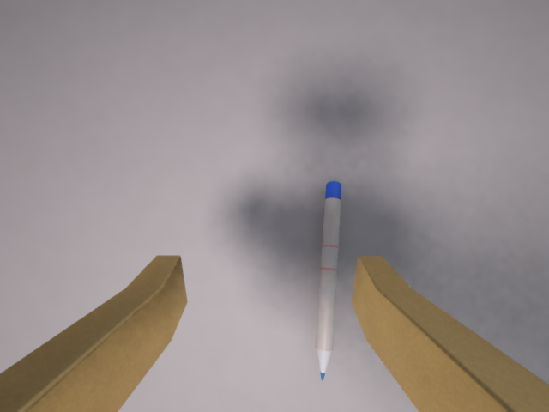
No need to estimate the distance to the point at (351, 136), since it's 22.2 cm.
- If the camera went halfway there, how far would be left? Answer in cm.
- 11.1 cm.
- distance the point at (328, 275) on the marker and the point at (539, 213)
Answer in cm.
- 16.6 cm.
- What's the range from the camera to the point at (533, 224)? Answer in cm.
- 19 cm.
